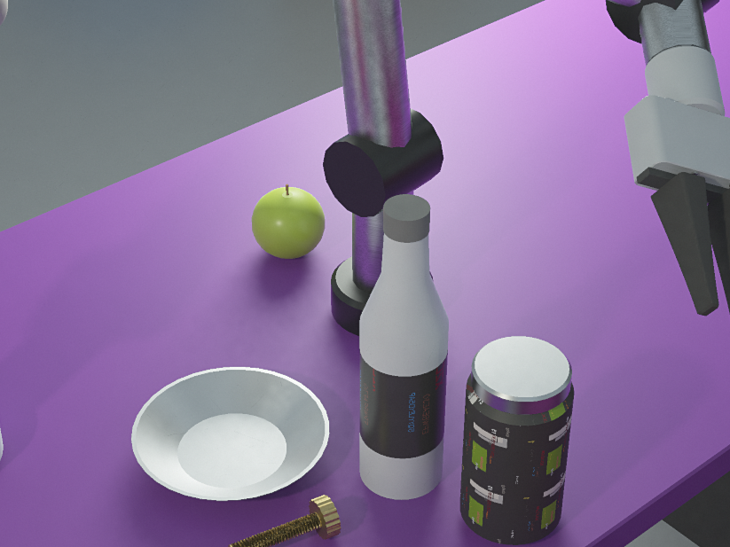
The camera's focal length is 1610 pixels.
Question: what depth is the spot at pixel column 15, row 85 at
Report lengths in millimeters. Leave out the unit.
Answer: 3278

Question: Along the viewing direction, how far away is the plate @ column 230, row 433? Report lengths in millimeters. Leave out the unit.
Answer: 1192

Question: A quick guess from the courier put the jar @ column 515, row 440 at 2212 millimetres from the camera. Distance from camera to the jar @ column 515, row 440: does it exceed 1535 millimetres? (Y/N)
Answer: N

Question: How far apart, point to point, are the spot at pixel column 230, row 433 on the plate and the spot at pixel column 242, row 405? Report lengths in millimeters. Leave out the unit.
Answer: 29

